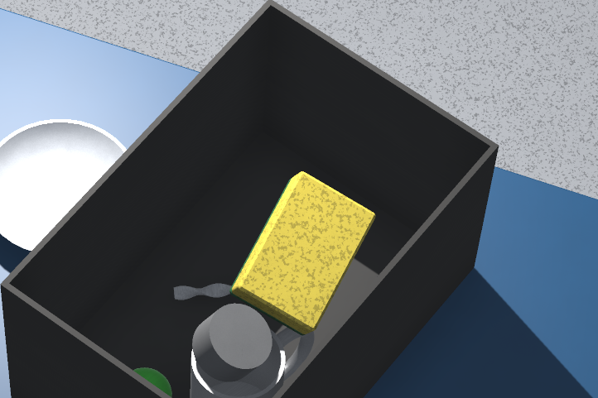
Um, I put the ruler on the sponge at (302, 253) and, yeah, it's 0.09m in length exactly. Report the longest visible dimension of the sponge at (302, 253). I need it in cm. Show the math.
Actual size = 9.0 cm (given)
There's nothing to calculate: the length is 9.0 cm.
